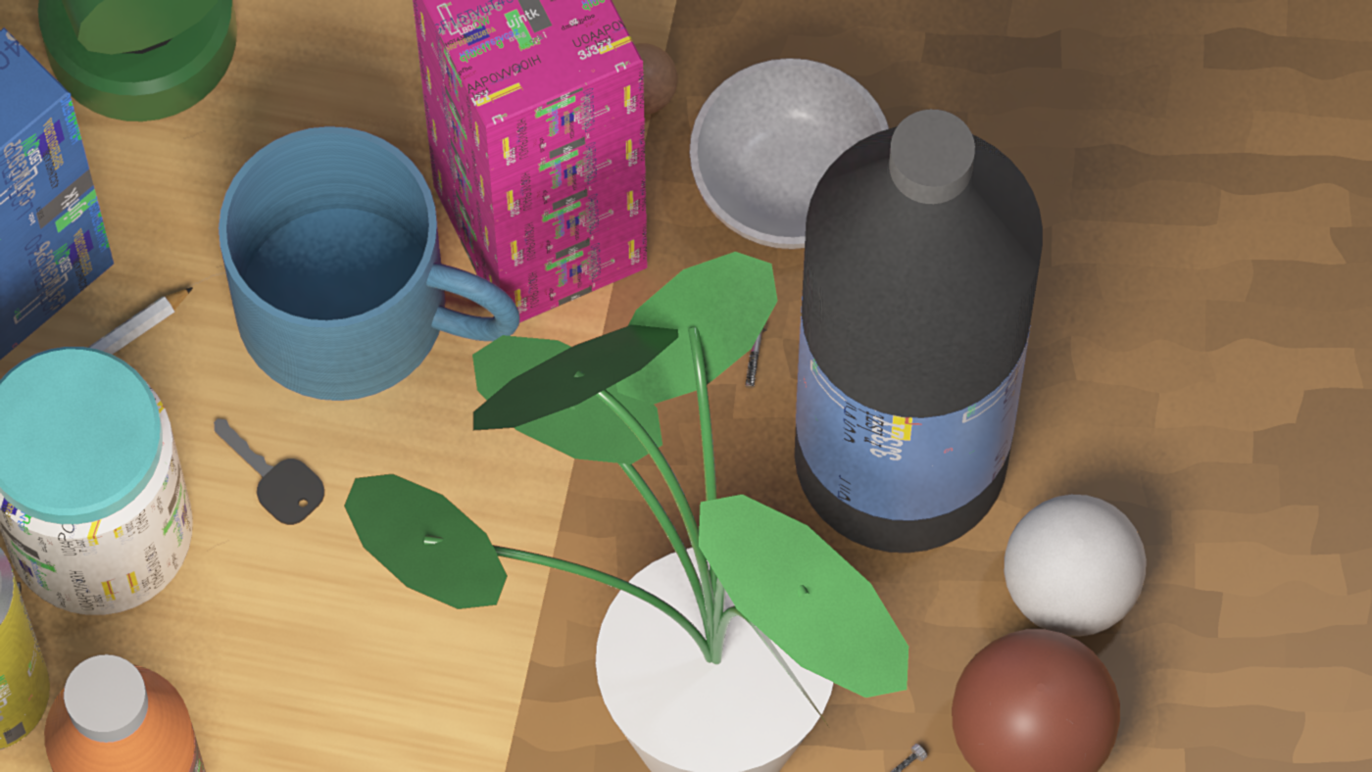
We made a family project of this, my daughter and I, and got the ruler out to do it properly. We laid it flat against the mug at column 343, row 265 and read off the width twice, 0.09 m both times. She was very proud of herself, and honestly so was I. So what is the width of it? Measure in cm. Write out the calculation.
Physical span ~ 9.0 cm (your figure)
There's nothing to calculate: the width is 9.0 cm.
